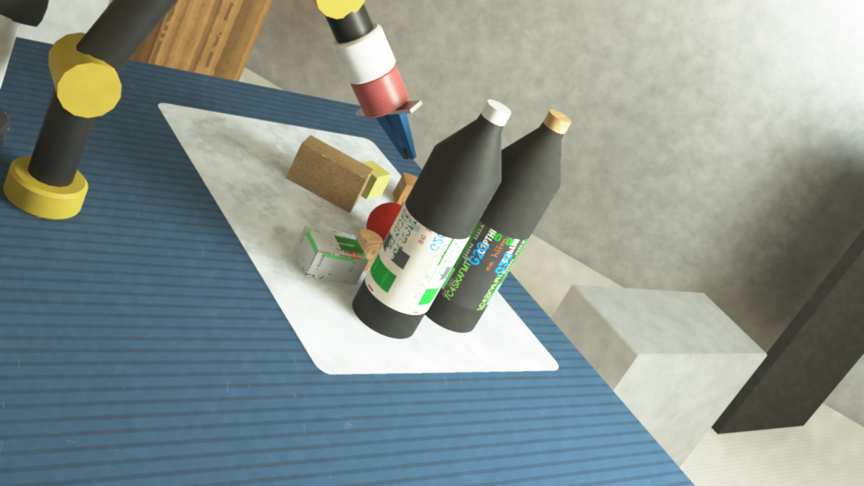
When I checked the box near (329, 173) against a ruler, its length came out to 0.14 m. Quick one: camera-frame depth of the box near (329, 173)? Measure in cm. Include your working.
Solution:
Actual size = 14.0 cm (given)
Opposite edges: (296, 155), (362, 191)
Size in the image = √((362 - 296)² + (191 - 155)²) = 75 px
Focal length ≈ 1000 px
Distance = focal length × actual size / size in the image = 1000 × 14.0 / 75 = 186.7 cm
